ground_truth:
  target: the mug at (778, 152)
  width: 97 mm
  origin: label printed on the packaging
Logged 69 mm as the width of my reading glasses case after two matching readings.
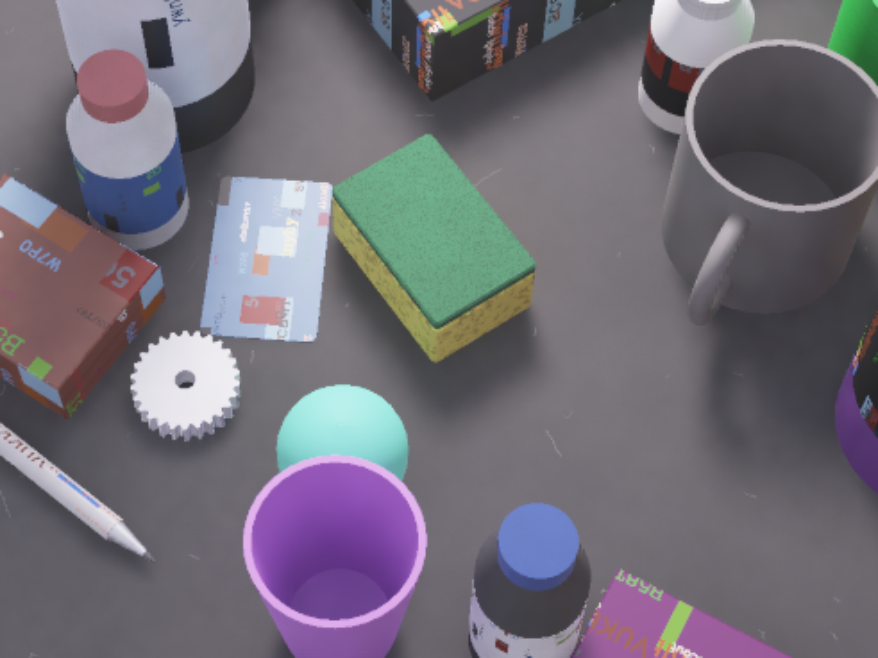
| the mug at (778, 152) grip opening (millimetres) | 97 |
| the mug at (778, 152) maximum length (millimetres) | 142 |
